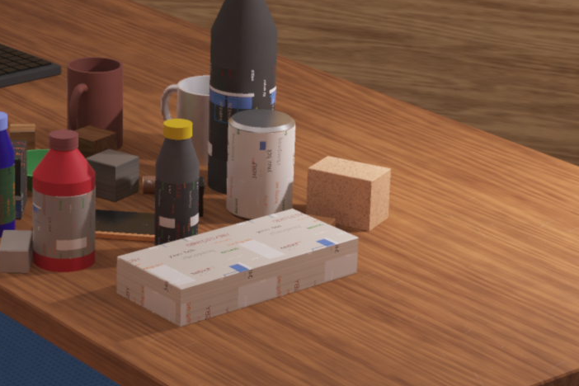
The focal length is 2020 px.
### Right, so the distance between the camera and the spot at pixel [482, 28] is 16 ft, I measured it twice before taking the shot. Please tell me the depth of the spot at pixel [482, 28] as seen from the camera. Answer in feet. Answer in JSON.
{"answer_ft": 16}

